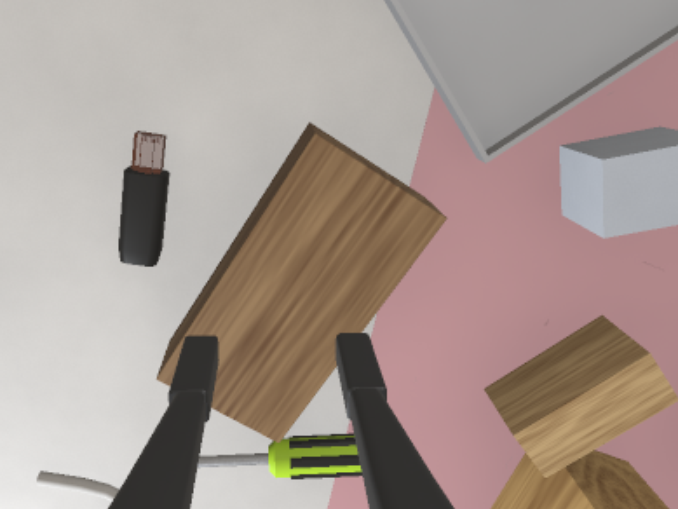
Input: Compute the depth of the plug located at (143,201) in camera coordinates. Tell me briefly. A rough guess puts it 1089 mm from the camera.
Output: The plug located at (143,201) has a depth from the camera of 224 mm.
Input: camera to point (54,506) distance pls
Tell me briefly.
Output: The distance between the lens and point (54,506) is 285 mm.
